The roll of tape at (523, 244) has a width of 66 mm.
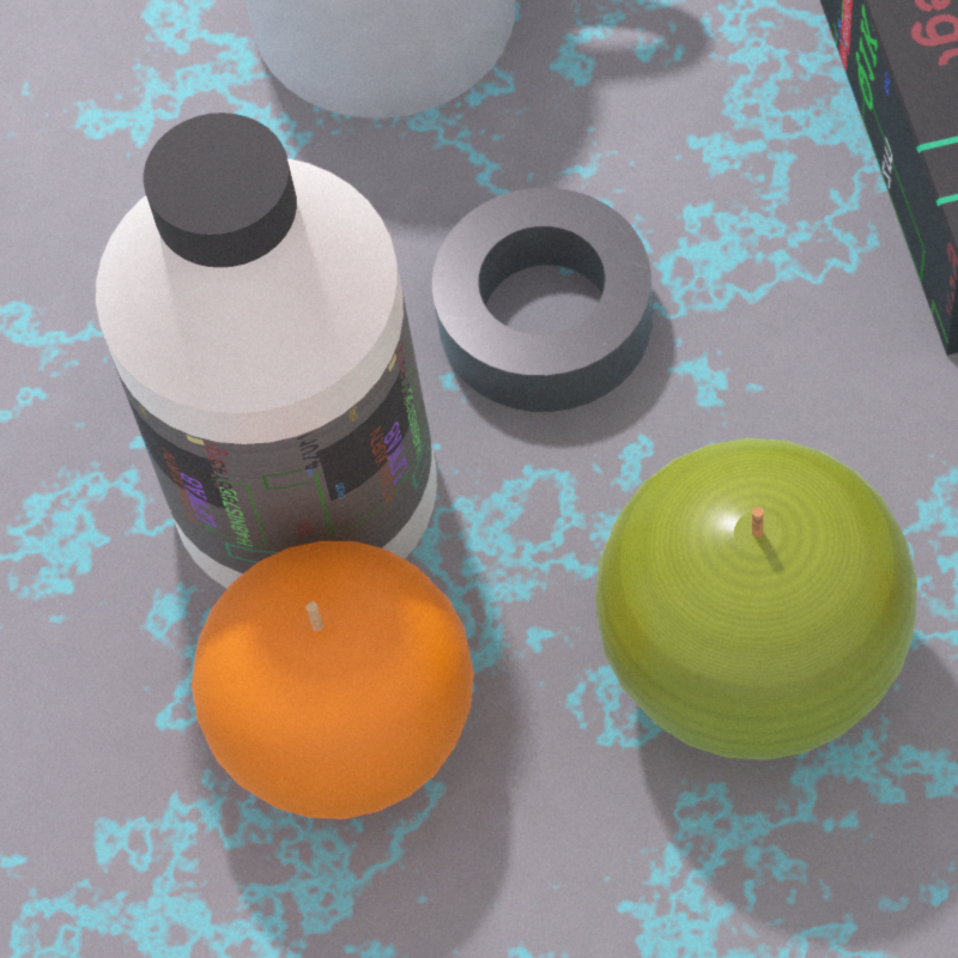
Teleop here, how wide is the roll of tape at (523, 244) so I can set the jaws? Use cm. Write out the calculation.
Actual span ≈ 6.6 cm (given)
So the width is 6.6 cm.
